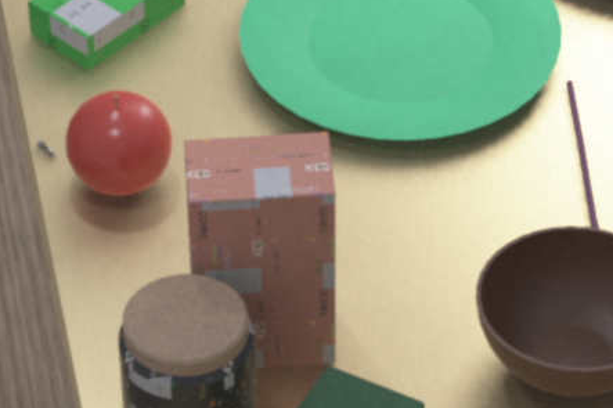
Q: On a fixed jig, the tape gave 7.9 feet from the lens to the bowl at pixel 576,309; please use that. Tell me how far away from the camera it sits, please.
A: 7.9 feet
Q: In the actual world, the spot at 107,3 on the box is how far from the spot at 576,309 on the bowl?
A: 1.6 feet
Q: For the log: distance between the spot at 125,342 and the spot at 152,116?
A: 0.9 feet
